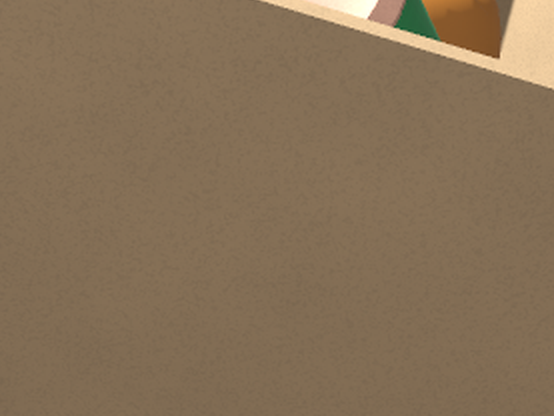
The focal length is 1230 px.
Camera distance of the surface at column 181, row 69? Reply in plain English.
Seen from the camera, the surface at column 181, row 69 lies at a depth of 240 millimetres.
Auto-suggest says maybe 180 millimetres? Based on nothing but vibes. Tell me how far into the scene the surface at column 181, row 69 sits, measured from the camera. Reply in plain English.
The camera sees the surface at column 181, row 69 at a depth of 240 millimetres.
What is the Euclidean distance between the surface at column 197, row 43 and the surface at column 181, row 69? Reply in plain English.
The Euclidean distance from the surface at column 197, row 43 to the surface at column 181, row 69 measures 7 millimetres.
